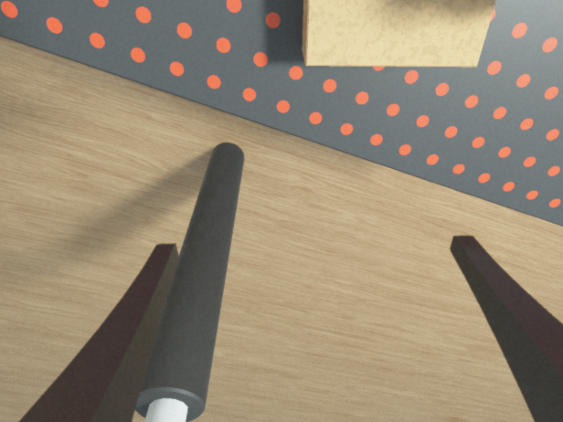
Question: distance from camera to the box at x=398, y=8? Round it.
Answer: Approximately 0.19 meters.

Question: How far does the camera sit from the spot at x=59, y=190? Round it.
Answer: Approximately 1.07 meters.

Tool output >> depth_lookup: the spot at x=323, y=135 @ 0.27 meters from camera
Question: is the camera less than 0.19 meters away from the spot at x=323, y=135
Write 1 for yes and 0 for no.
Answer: 0

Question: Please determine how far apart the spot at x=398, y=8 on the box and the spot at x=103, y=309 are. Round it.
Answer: Approximately 1.47 meters.

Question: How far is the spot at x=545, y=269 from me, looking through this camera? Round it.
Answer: Approximately 1.28 meters.

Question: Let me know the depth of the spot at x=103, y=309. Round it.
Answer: Approximately 1.38 meters.

